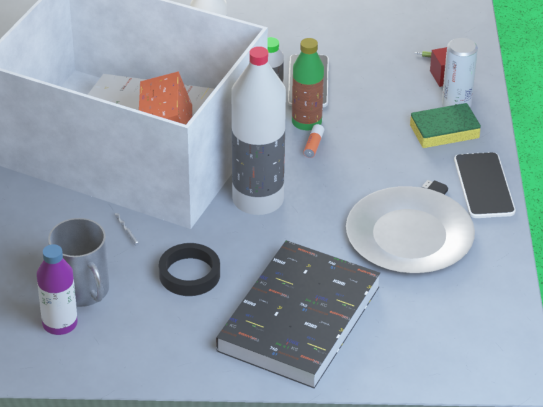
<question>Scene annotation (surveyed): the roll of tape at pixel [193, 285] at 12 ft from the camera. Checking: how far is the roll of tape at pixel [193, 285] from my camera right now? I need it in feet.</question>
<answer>The roll of tape at pixel [193, 285] is at a depth of 12 ft.</answer>
